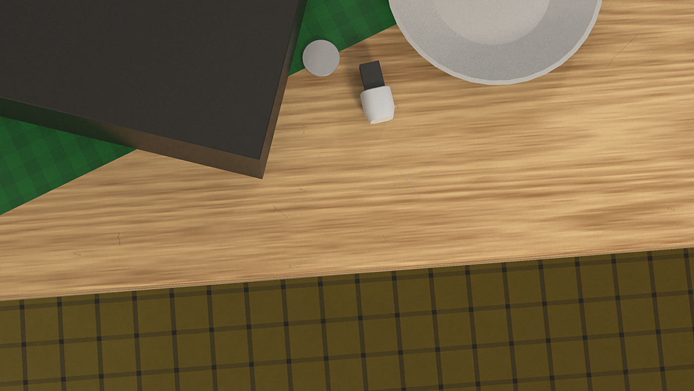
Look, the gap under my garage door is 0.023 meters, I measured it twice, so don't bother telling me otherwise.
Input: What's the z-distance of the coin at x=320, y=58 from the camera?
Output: 0.98 meters
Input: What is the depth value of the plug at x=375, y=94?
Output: 0.96 meters
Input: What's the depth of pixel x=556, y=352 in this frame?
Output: 1.67 meters
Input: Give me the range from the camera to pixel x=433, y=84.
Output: 0.99 meters
